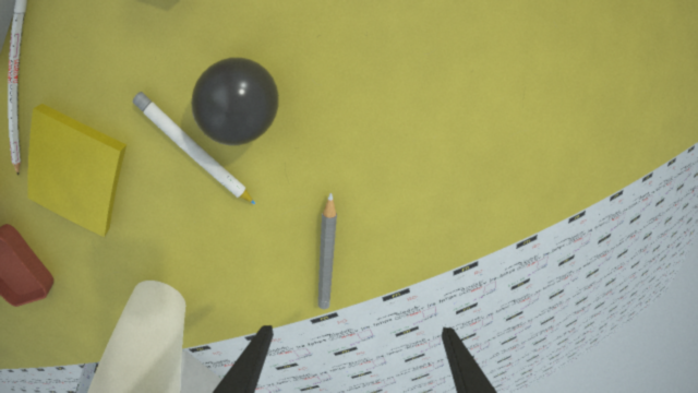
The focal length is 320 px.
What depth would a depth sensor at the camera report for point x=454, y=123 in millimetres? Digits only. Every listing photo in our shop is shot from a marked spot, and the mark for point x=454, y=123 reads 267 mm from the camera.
267
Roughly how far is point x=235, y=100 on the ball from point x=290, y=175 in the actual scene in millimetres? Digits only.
103
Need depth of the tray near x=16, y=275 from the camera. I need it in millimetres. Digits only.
256
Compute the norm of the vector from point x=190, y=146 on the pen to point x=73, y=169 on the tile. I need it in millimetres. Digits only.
117
